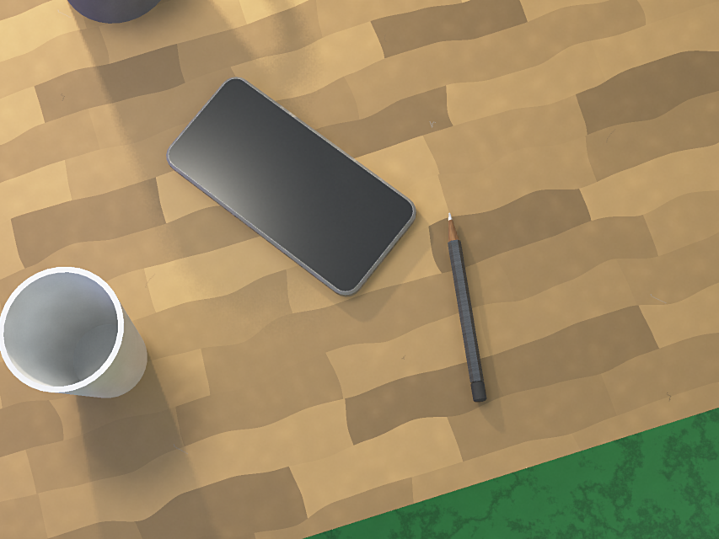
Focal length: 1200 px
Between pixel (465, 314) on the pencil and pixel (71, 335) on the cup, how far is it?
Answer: They're about 238 mm apart.
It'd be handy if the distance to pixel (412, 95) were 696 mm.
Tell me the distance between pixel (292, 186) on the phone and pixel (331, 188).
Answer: ~25 mm
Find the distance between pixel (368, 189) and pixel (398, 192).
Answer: 18 mm
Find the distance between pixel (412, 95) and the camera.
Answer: Close to 765 mm.
